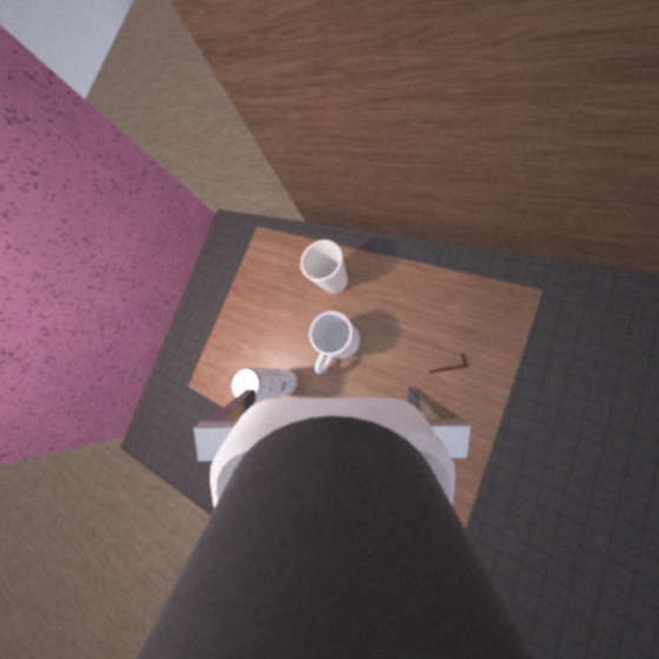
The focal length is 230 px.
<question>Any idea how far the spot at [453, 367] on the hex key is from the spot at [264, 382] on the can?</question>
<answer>~31.3 cm</answer>
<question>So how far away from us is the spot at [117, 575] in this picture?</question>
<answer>~152.7 cm</answer>
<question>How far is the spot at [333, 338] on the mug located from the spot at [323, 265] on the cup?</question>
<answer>~14.9 cm</answer>
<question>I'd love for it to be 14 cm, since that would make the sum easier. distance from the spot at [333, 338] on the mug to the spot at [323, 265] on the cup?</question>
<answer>~14.9 cm</answer>
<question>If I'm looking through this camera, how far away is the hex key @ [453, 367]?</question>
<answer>~38.8 cm</answer>
